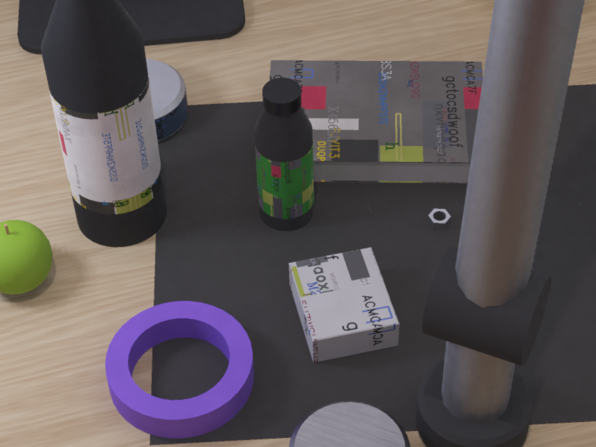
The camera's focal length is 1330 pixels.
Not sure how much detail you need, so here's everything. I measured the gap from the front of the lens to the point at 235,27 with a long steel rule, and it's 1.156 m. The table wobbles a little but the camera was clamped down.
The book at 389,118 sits 1.05 m from the camera.
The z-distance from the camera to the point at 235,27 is 1.156 m.
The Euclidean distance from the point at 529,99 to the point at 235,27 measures 0.528 m.
